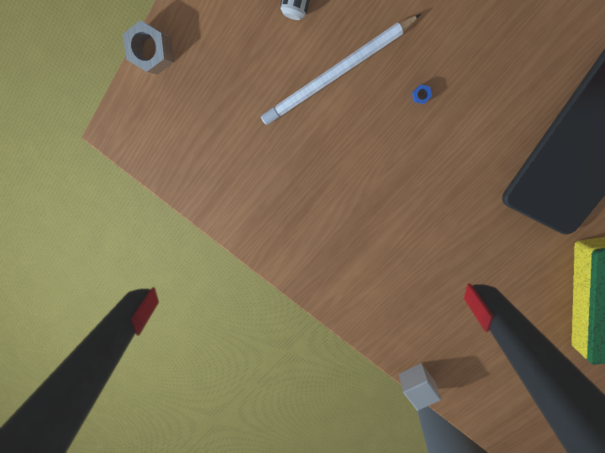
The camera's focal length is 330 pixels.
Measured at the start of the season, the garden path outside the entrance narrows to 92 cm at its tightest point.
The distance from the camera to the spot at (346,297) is 33.2 cm.
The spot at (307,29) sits 26.5 cm from the camera.
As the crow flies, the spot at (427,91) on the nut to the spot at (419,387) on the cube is 27 cm.
